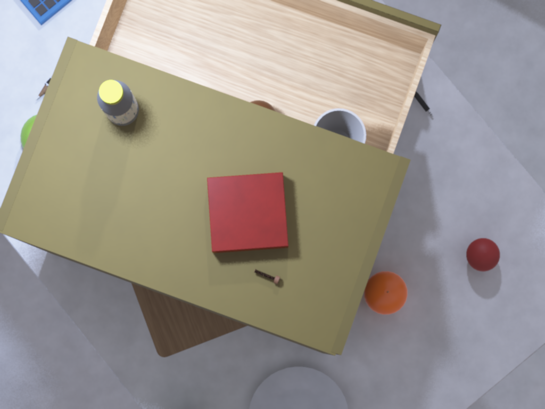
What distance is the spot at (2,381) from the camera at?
2.73 metres
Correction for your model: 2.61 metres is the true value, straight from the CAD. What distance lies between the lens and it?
2.61 metres
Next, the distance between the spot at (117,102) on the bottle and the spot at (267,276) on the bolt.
0.3 metres
